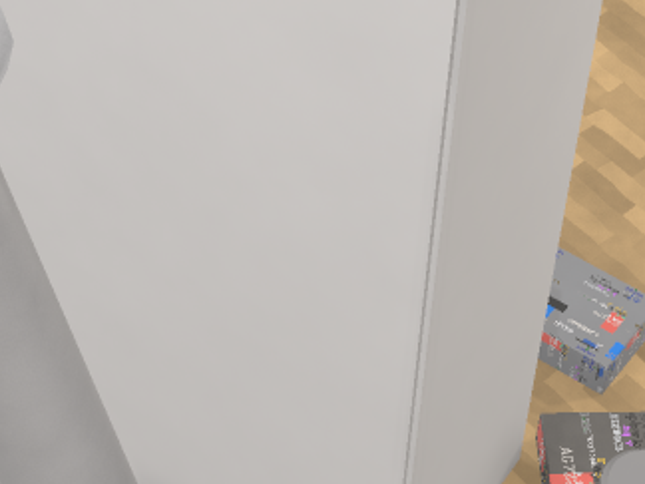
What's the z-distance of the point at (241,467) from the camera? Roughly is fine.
about 1.21 m
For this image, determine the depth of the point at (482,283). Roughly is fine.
about 1.07 m
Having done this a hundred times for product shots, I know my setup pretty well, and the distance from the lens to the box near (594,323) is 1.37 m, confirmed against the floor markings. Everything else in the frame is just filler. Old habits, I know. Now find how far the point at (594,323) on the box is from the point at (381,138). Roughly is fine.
about 0.46 m
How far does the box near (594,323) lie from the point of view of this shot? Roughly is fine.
1.37 m
